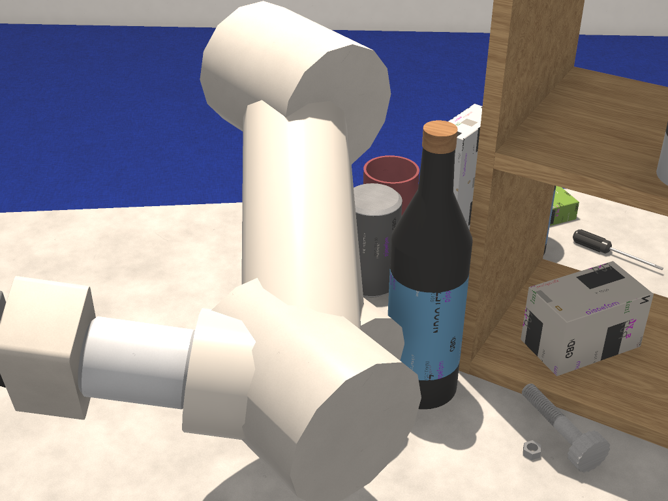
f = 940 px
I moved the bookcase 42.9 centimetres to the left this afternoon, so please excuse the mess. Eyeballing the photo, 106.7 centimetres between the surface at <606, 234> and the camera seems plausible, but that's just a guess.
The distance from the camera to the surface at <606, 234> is 122 centimetres.
